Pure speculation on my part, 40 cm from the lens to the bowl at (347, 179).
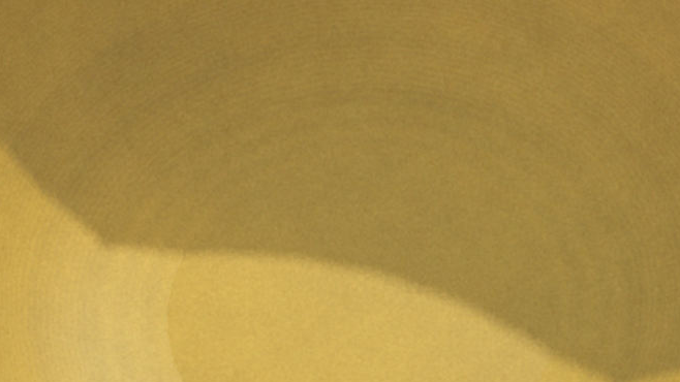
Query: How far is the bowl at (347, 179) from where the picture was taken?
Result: 49 cm or so.
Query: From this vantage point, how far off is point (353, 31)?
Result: Close to 50.1 cm.
